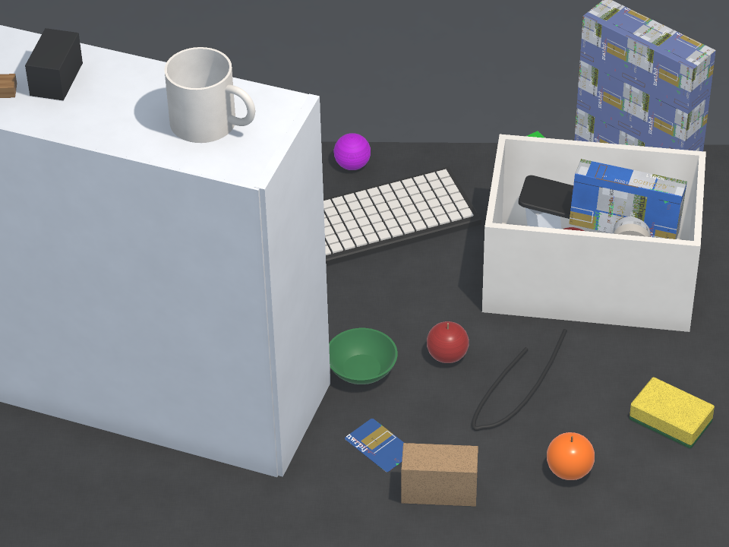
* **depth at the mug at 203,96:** 2.61 m
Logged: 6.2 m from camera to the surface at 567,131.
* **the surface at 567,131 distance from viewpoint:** 6.2 m
